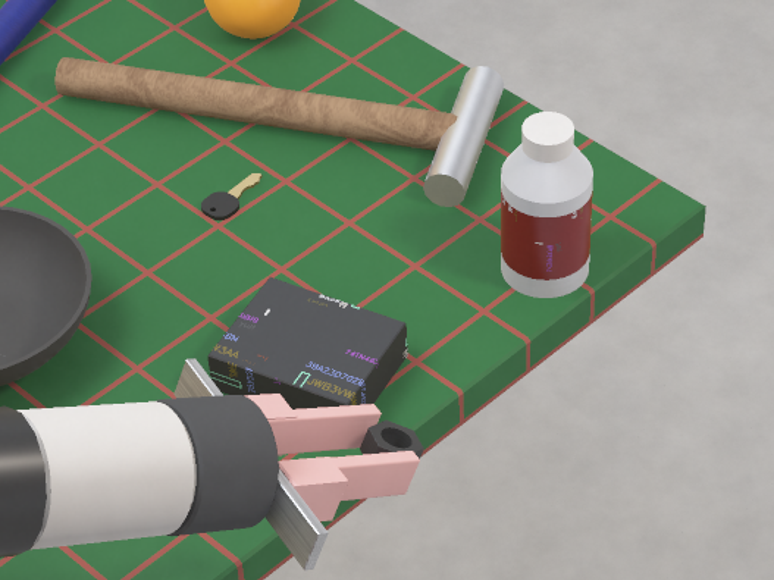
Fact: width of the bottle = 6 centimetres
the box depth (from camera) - 140 centimetres
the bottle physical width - 6 centimetres
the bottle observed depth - 142 centimetres
